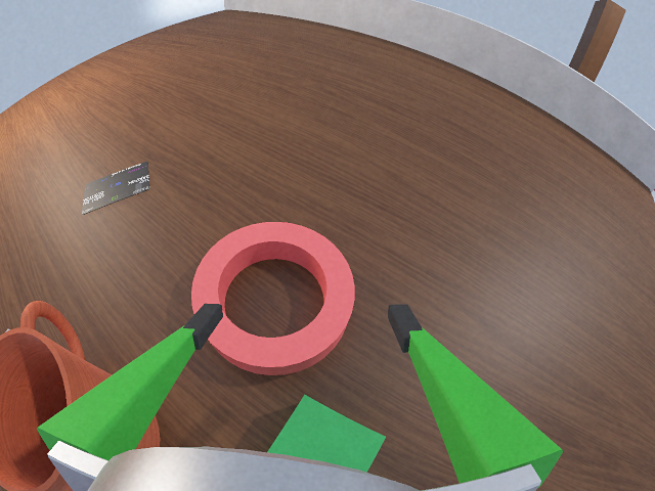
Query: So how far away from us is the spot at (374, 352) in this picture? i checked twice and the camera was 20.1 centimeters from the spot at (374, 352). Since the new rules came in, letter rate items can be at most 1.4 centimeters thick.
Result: 20.1 centimeters
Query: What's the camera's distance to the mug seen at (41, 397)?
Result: 11.6 centimeters
